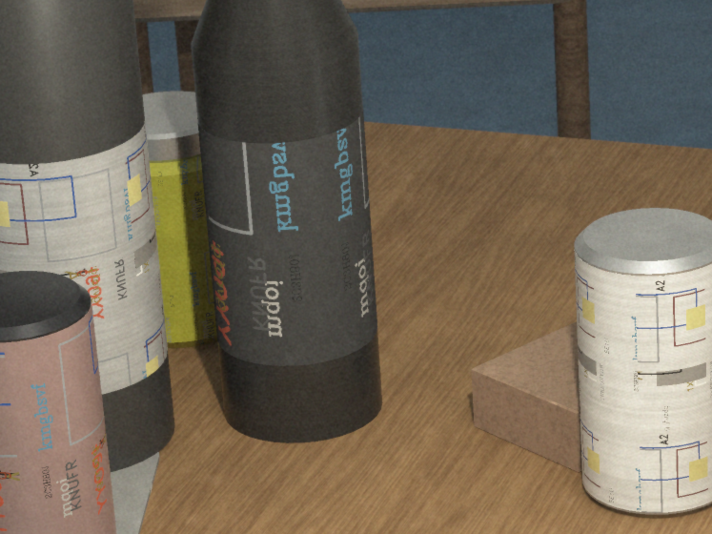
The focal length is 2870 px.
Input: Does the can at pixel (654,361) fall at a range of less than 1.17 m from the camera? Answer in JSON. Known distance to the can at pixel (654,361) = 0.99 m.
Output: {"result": true}
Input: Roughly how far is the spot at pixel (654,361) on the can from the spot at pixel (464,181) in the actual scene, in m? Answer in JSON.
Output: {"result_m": 0.34}
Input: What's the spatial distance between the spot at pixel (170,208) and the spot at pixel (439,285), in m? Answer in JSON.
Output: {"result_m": 0.13}
